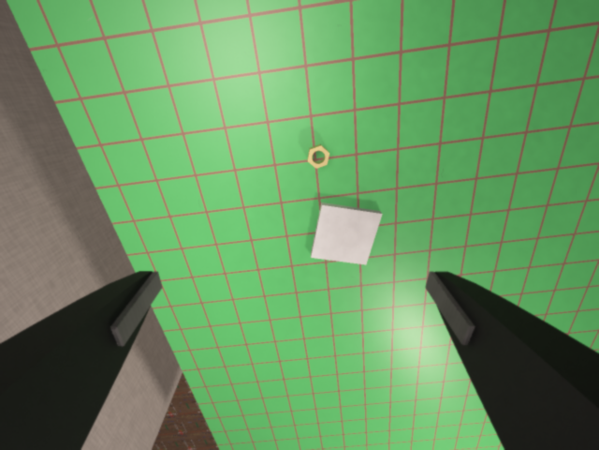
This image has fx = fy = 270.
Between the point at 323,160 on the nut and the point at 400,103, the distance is 8.7 centimetres.
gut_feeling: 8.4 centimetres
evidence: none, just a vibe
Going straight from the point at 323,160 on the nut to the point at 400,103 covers 8.7 centimetres.
